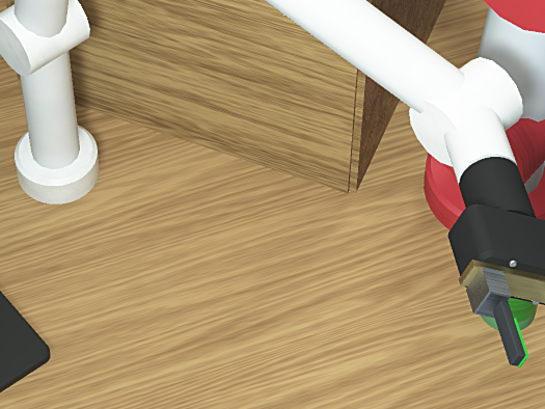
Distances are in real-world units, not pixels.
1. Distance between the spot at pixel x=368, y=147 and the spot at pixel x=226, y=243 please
0.15 m
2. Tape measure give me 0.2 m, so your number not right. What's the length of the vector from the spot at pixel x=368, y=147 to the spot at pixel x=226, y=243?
0.2 m
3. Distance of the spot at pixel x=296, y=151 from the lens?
2.11 m
